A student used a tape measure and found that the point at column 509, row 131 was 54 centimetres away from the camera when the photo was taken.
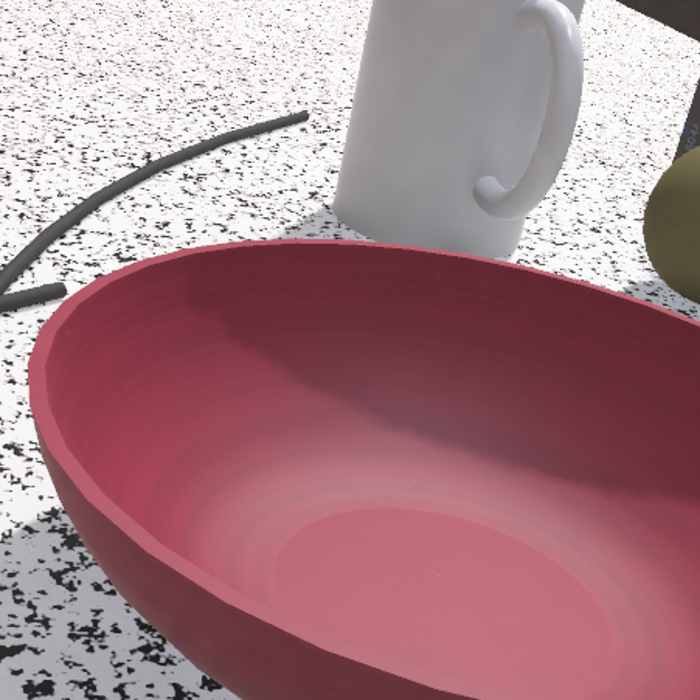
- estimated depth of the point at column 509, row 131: 54 centimetres
